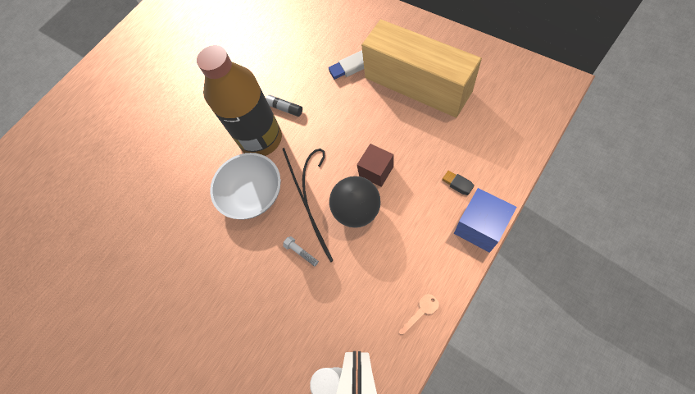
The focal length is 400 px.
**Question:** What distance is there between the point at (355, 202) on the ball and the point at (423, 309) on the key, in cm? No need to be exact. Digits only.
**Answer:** 13

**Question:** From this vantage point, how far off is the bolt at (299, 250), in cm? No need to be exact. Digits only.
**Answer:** 45

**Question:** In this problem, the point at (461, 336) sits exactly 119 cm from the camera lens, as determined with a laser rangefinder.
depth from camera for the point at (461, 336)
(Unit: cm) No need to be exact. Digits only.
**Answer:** 119

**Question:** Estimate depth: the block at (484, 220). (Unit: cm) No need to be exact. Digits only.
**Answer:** 41

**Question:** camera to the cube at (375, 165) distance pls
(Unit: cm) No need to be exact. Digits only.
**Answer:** 46

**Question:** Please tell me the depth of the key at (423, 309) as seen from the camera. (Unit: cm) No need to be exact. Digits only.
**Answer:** 42

